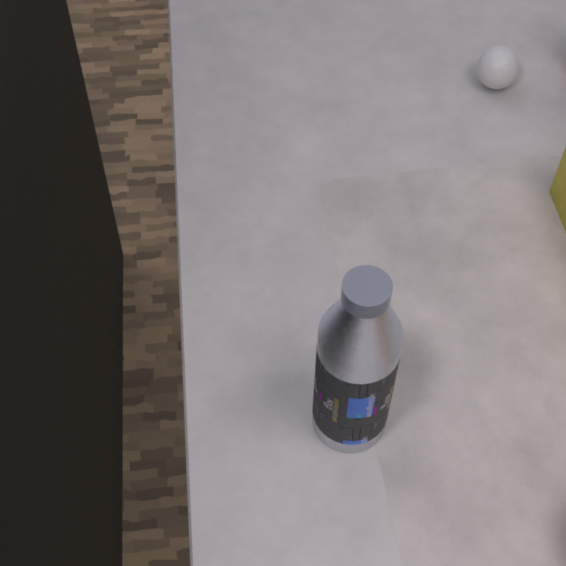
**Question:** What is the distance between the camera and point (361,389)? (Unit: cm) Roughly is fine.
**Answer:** 59

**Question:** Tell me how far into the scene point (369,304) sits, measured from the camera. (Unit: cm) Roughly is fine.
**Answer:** 53

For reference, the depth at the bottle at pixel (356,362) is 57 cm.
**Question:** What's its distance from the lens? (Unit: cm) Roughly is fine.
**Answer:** 57

